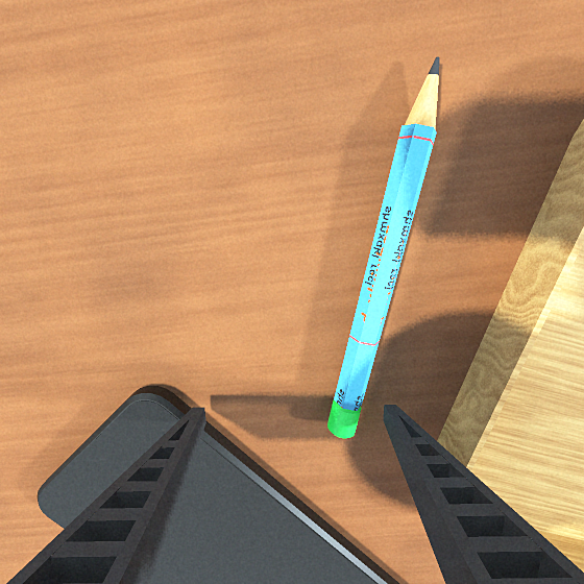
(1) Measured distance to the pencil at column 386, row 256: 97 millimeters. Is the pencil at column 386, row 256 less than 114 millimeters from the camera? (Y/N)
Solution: Y
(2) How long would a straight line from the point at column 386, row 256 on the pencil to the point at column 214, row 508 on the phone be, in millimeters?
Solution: 115 millimeters
